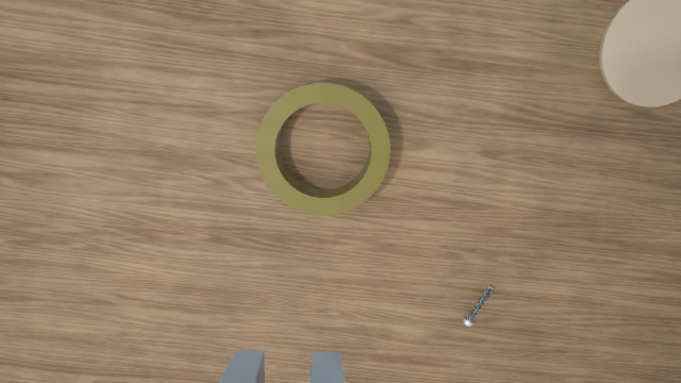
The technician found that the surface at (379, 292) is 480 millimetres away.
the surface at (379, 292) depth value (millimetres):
480
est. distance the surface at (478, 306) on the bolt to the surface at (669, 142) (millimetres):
248
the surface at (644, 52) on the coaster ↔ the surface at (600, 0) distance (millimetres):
63
